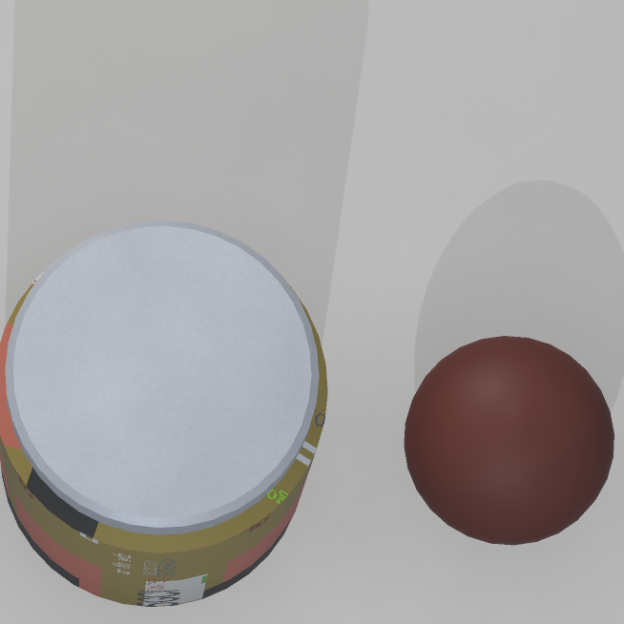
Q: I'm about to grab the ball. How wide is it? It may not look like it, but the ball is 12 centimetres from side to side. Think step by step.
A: Physical span = 12.0 cm, as given
So the width is 12.0 cm.
